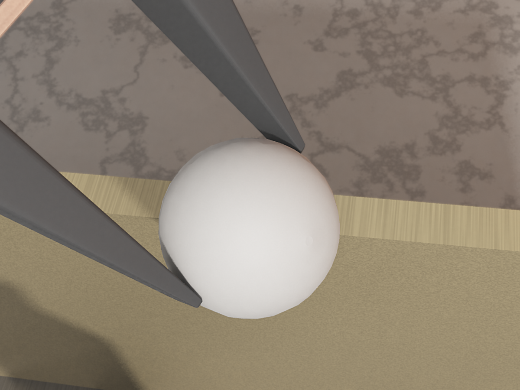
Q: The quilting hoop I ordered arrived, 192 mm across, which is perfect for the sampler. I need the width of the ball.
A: 61 mm
